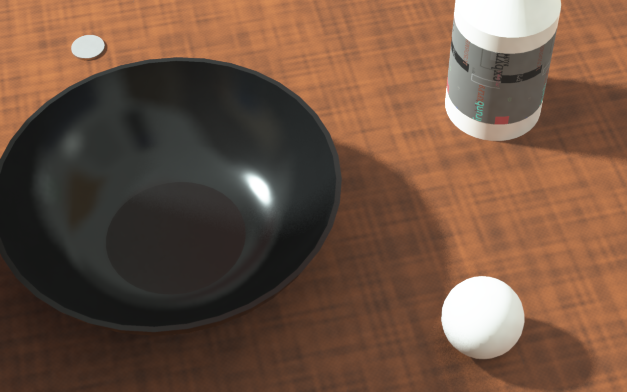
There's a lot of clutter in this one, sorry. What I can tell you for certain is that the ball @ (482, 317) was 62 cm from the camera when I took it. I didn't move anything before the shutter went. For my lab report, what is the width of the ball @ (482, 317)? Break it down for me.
Depth = 62.0 cm (your figure)
Edge pixels: (453, 288), (512, 347)
Apparent size = sqrt((512 - 453)^2 + (347 - 288)^2) = 83 px
Focal length ≈ 1200 px
Physical size = depth * apparent size / focal length = 62.0 * 83 / 1200 = 4.3 cm
